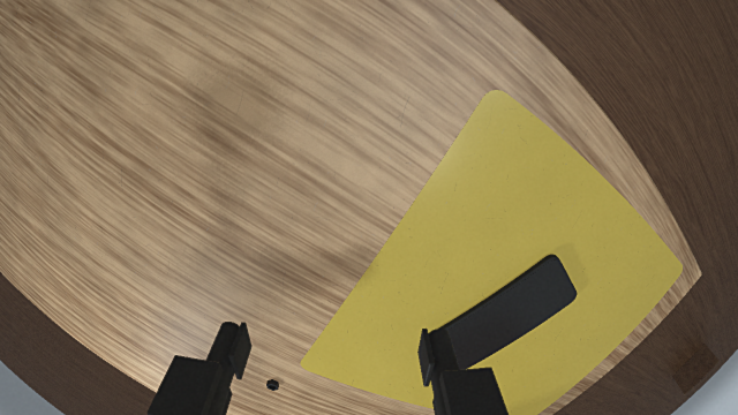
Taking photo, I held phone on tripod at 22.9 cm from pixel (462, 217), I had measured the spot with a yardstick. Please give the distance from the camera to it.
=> 22.9 cm
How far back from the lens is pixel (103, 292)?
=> approximately 26.5 cm
